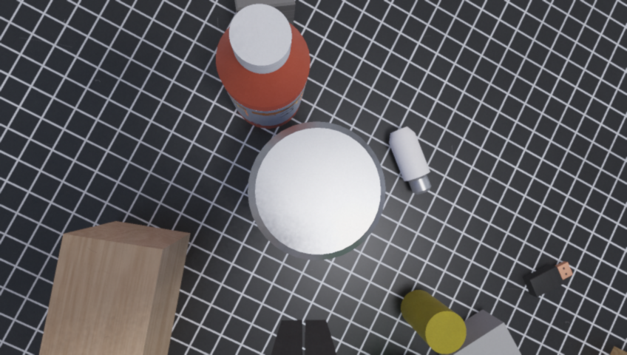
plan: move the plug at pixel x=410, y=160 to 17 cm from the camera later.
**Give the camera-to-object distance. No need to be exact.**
About 29 cm

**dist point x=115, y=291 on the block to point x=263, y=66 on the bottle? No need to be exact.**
About 16 cm

